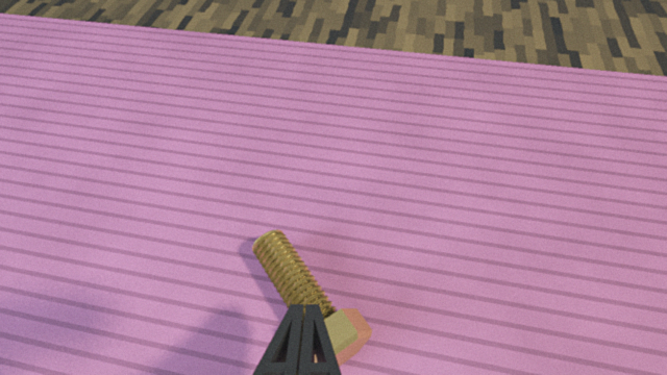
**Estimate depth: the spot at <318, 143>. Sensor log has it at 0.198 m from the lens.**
0.198 m

